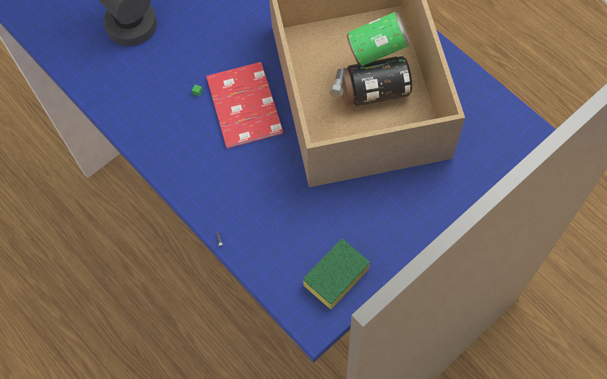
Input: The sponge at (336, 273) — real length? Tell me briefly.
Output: The overall length of the sponge at (336, 273) works out to 0.12 metres.
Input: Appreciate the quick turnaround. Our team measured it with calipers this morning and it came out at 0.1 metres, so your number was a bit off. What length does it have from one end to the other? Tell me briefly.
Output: The span of the sponge at (336, 273) along its longest direction is 0.1 metres.
